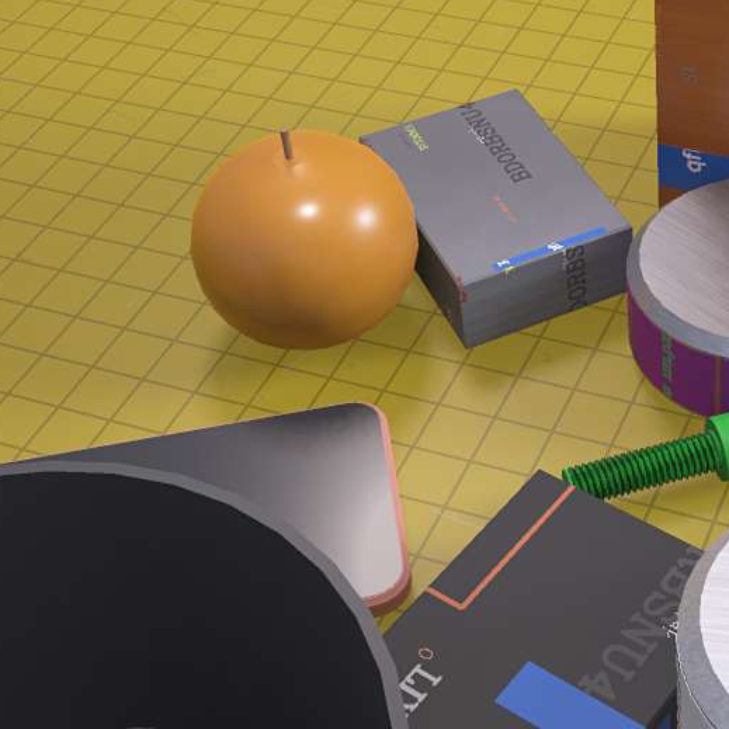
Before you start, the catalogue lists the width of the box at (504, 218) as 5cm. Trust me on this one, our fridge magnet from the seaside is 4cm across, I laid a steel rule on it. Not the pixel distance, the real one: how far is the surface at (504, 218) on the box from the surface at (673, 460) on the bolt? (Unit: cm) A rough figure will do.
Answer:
9
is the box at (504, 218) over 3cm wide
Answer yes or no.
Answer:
Yes
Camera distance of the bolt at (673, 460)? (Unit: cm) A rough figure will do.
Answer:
38
